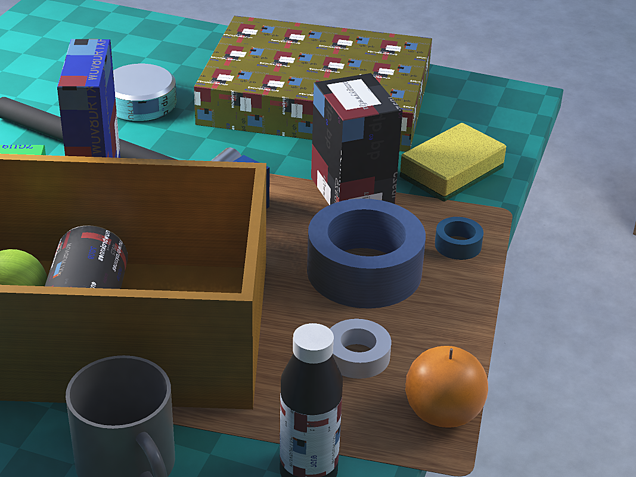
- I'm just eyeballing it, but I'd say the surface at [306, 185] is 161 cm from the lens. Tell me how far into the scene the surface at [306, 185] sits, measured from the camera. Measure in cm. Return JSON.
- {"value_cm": 128.5}
